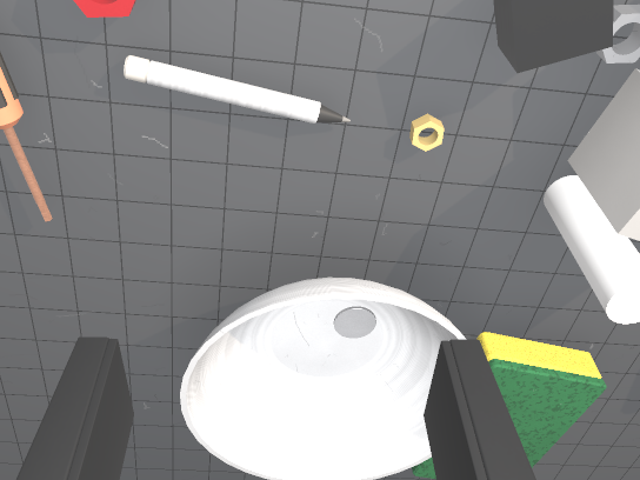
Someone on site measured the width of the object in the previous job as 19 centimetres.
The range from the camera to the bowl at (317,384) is 37.7 centimetres.
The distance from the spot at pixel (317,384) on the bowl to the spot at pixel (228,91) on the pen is 19.3 centimetres.
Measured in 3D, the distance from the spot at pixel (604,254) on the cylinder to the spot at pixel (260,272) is 15.9 centimetres.
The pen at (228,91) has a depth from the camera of 25.5 centimetres.
